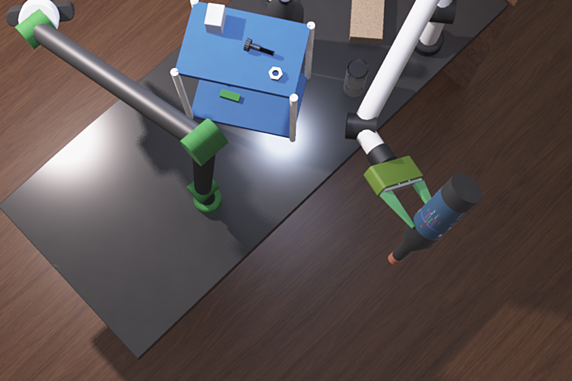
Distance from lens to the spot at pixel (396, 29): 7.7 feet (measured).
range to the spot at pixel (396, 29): 7.7 feet.
